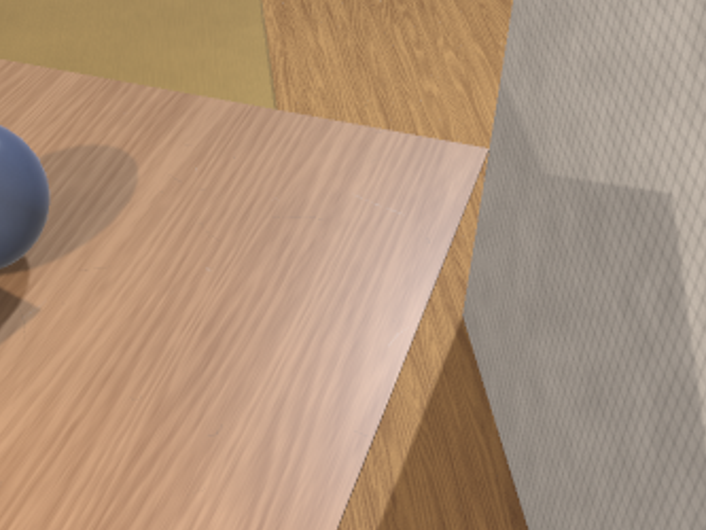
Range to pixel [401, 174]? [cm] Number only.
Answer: 54.9
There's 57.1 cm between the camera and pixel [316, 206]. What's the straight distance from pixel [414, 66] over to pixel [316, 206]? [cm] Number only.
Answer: 200.6
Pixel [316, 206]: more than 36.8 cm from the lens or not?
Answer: Yes.
